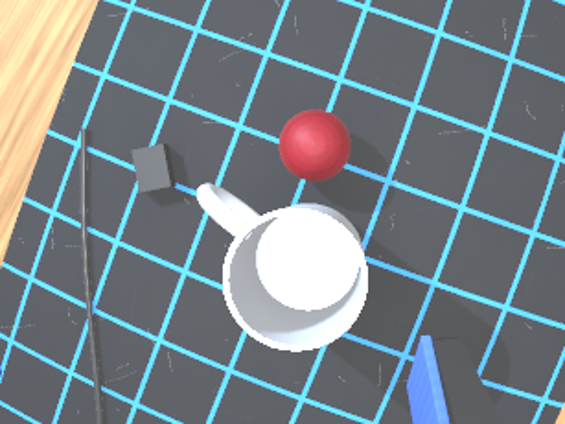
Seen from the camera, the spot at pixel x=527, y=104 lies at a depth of 39.3 centimetres.
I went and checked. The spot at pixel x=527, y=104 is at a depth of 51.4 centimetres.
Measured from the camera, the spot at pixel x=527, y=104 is 51.4 centimetres away.
